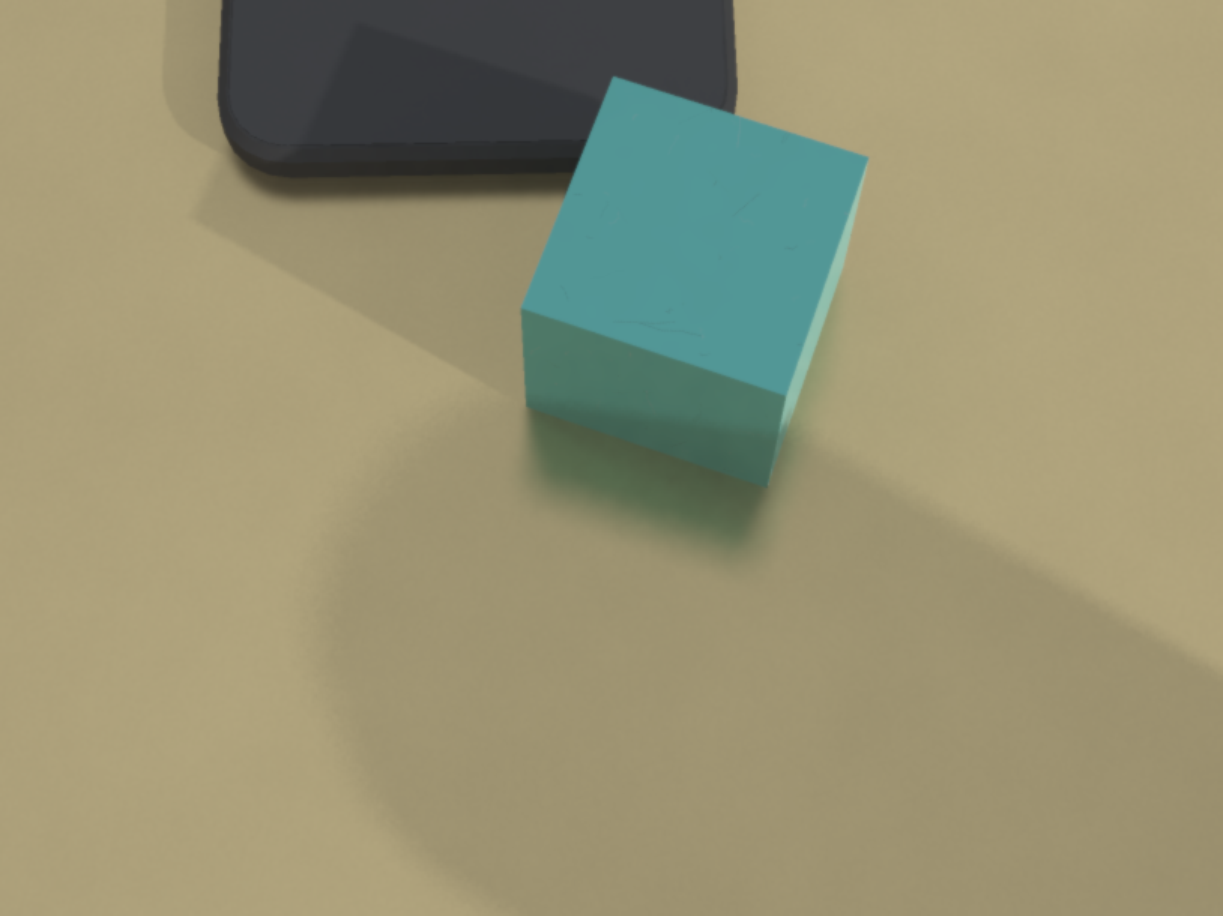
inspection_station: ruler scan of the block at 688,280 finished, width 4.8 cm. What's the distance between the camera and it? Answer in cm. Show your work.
Actual span: about 4.8 cm (as stated)
Edges: (551, 232), (823, 324)
Span in the image = sqrt((823 - 551)^2 + (324 - 232)^2) = 287 px
Focal length: about 2500 px
Depth = focal length * actual span / span in the image = 2500 * 4.8 / 287 = 41.8 cm
